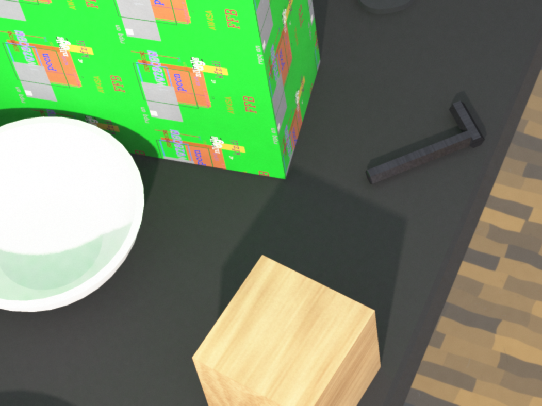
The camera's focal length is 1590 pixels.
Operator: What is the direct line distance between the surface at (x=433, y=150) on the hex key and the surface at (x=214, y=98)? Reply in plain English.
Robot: The straight-line distance between the surface at (x=433, y=150) on the hex key and the surface at (x=214, y=98) is 9.3 centimetres.
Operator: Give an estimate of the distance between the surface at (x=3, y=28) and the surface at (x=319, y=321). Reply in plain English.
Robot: A straight line from the surface at (x=3, y=28) to the surface at (x=319, y=321) would be 16.3 centimetres long.
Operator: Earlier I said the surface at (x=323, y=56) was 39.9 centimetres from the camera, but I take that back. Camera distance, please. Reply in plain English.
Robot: Measured from the camera, the surface at (x=323, y=56) is 66.5 centimetres away.
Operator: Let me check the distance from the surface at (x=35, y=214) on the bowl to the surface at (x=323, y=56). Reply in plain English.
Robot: A string stretched from the surface at (x=35, y=214) on the bowl to the surface at (x=323, y=56) would measure 13.7 centimetres.
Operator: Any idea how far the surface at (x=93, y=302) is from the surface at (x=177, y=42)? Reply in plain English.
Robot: As the crow flies, the surface at (x=93, y=302) to the surface at (x=177, y=42) is 11.3 centimetres.
